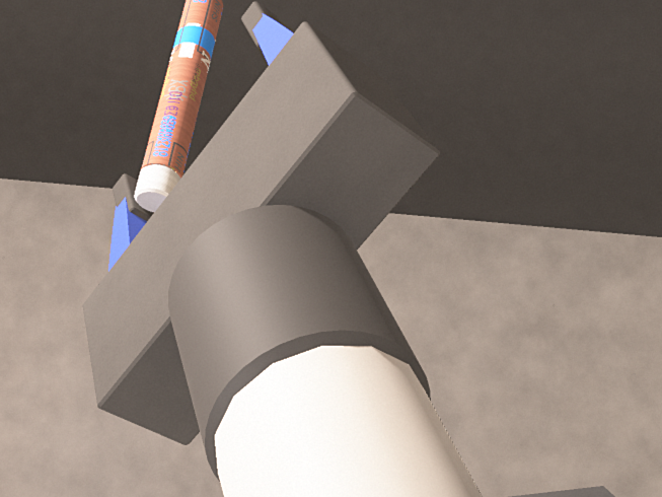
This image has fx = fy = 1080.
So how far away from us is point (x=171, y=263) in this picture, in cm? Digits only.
30.5
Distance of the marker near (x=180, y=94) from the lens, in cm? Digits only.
39.2
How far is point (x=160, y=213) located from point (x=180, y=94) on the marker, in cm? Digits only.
8
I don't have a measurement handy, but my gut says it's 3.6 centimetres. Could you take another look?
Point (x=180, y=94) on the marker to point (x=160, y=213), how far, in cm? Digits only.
8
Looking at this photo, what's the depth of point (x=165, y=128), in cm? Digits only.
38.4
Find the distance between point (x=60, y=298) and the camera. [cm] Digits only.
142.3
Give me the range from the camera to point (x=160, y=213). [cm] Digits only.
32.7
